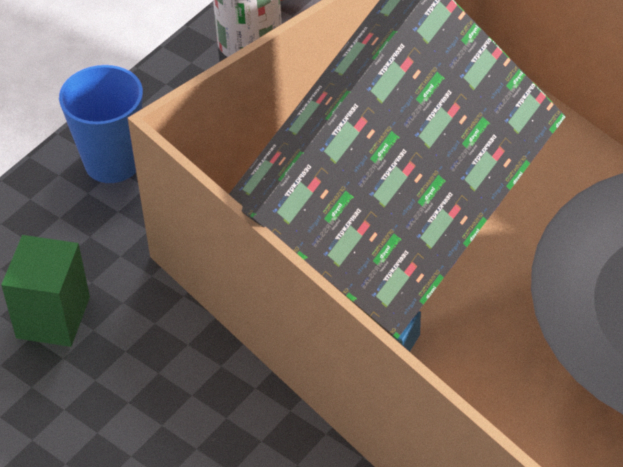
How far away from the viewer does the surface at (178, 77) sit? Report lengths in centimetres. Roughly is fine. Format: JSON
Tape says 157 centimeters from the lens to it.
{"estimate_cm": 157}
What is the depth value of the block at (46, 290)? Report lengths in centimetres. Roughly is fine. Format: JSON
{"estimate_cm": 132}
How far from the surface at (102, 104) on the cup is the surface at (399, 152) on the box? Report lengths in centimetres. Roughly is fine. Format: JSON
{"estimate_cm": 34}
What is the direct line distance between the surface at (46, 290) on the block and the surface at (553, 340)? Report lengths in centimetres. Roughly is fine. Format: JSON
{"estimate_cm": 40}
